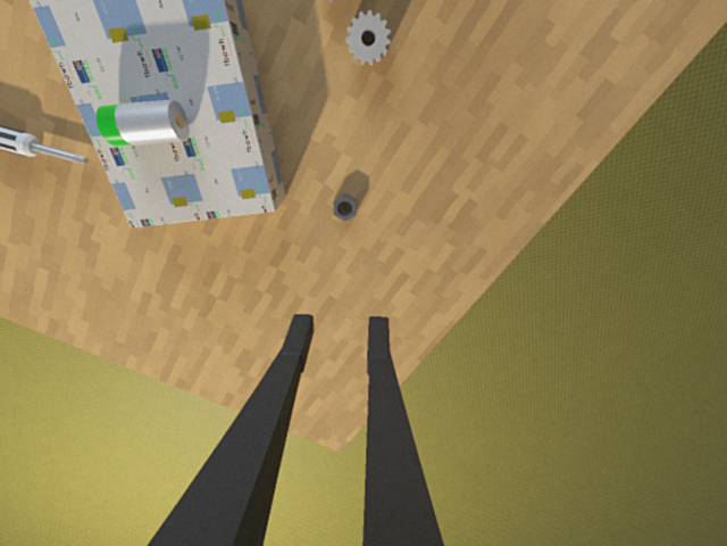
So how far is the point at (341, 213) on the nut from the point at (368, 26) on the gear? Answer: Roughly 177 millimetres.
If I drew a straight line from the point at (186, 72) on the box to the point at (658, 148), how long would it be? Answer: Roughly 1306 millimetres.
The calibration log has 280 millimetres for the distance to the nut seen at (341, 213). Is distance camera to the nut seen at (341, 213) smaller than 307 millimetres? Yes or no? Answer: Yes.
